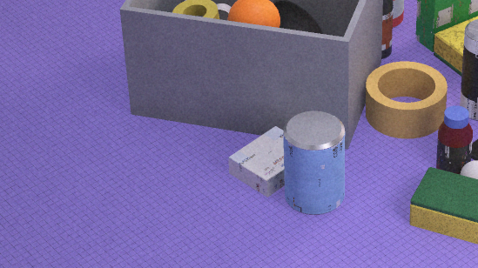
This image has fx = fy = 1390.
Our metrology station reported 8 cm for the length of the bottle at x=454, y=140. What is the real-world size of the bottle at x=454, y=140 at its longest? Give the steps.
Physical size ≈ 8.0 cm (as stated)
So the length is 8.0 cm.
